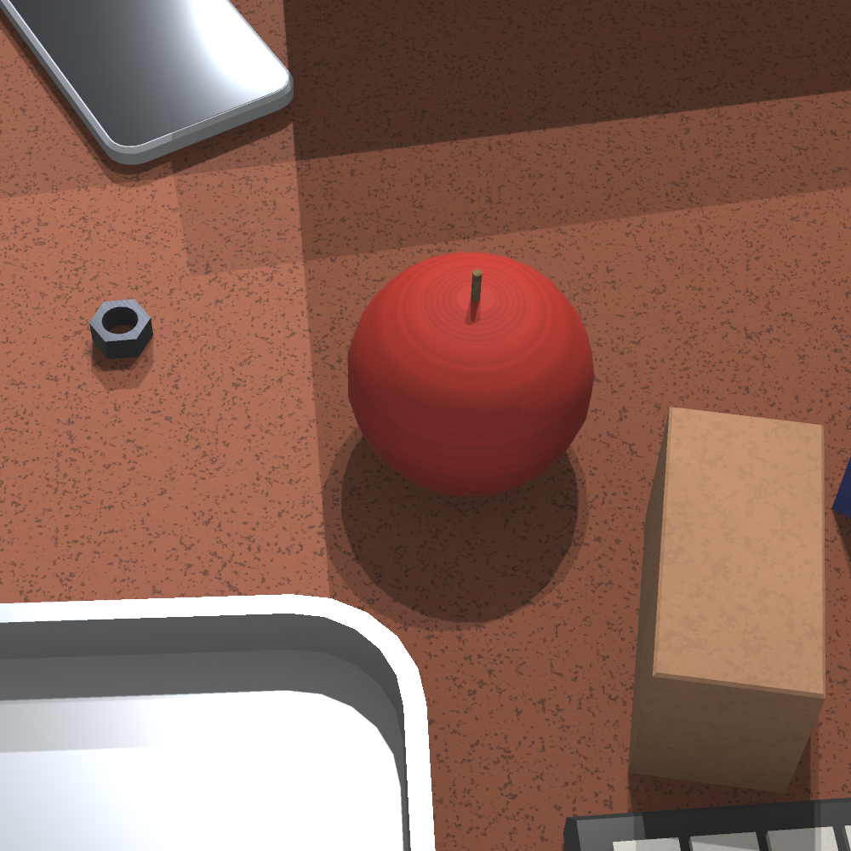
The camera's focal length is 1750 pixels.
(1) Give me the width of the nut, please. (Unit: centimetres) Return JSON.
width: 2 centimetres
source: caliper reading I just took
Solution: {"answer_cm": 2}
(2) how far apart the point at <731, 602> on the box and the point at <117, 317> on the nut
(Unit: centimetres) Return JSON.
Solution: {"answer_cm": 24}
